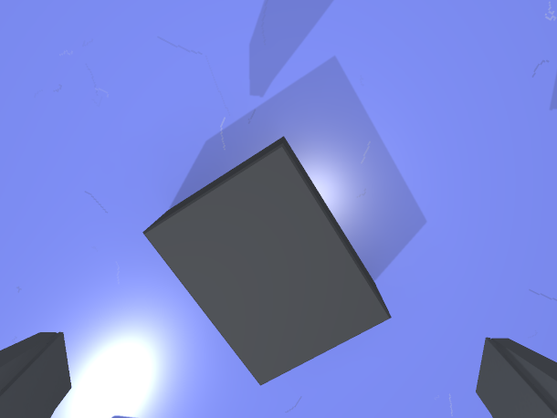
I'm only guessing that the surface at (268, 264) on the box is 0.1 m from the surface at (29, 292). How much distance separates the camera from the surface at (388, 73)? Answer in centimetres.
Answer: About 14.7 cm.
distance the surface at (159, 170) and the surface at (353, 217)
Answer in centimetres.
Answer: About 8.7 cm.
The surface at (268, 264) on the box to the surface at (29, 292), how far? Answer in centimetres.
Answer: About 12.3 cm.
